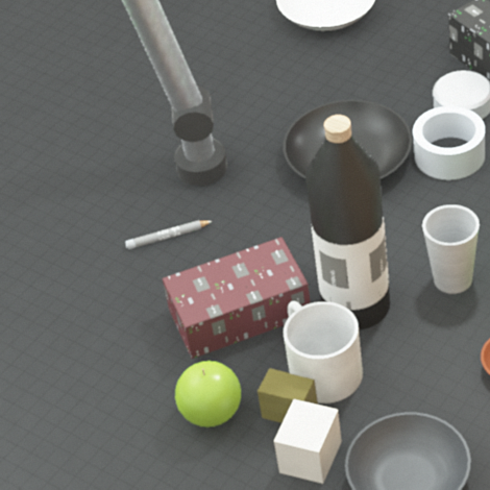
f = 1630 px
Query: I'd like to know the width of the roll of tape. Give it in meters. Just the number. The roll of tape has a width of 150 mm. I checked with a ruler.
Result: 0.15
